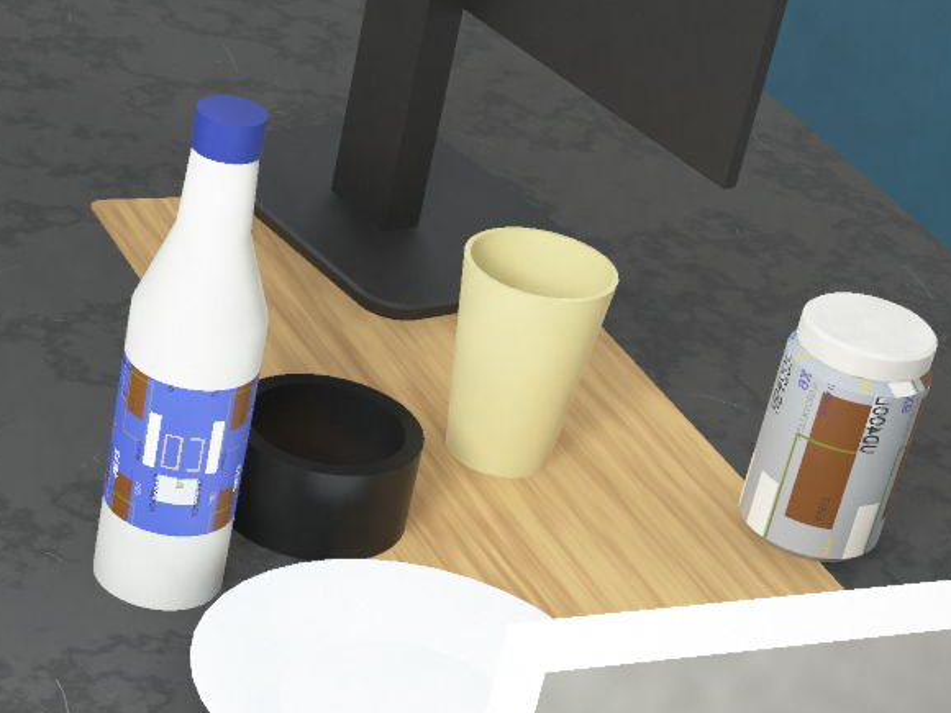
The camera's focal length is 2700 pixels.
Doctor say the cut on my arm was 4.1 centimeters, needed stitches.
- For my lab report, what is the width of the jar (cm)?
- 7 centimeters
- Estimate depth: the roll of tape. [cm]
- 125.4 centimeters
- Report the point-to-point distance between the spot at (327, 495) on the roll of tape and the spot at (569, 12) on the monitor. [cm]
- 33.8 centimeters
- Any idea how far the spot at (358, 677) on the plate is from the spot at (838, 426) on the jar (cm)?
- 28.3 centimeters
